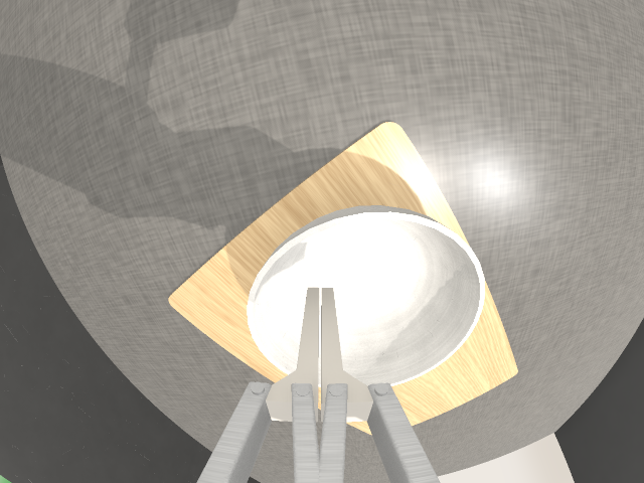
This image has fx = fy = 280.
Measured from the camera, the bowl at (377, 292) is 19.5 centimeters away.
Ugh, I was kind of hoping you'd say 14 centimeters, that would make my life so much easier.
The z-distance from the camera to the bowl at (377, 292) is 19.5 centimeters.
